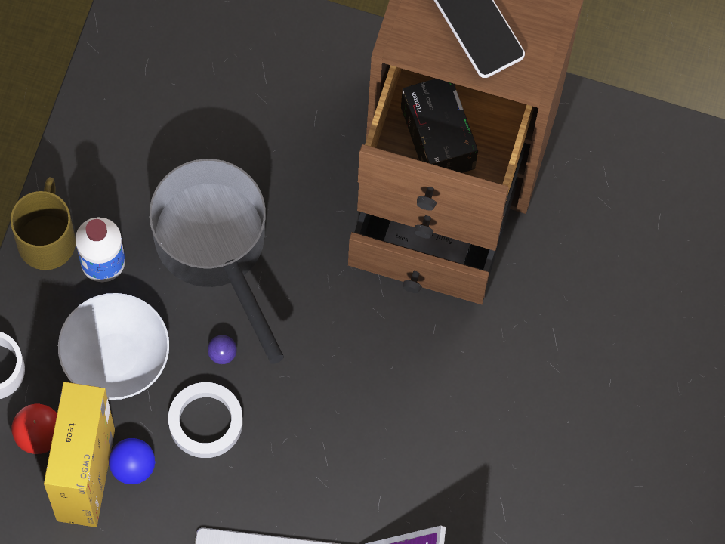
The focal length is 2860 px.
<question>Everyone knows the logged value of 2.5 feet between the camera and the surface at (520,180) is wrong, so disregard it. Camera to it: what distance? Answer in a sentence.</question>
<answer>It's about 14.1 feet away.</answer>
